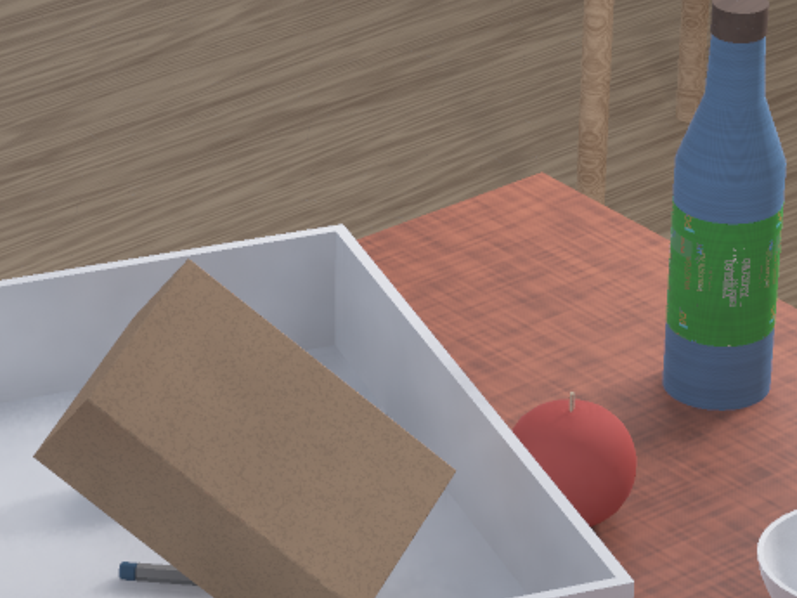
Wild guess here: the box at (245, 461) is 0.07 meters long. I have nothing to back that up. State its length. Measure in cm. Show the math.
Depth ≈ 201.6 cm
Endpoints: (108, 355), (389, 575)
Span in the image = √((389 - 108)² + (575 - 355)²) = 357 px
Focal length ≈ 4170 px
Physical span = depth · span in the image / focal length = 201.6 · 357 / 4170 = 17.3 cm
